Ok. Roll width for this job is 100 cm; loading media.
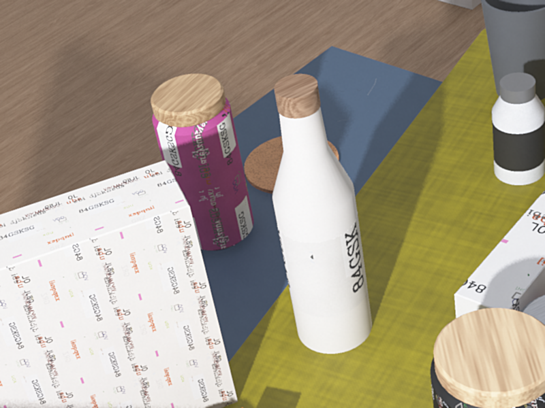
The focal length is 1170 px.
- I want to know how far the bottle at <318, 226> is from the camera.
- It's roughly 84 cm from the lens.
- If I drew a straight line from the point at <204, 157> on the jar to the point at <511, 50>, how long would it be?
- My estimate is 32.9 cm.
